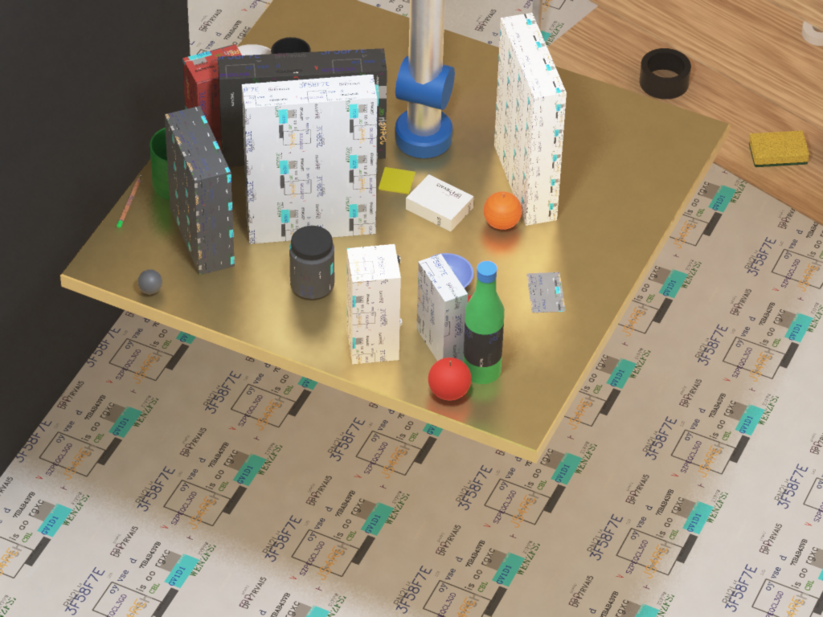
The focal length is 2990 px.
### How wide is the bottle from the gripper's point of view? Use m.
roughly 0.06 m

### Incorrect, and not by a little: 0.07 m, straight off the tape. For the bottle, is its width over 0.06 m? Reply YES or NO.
YES

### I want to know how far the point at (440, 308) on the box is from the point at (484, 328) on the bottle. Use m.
roughly 0.09 m

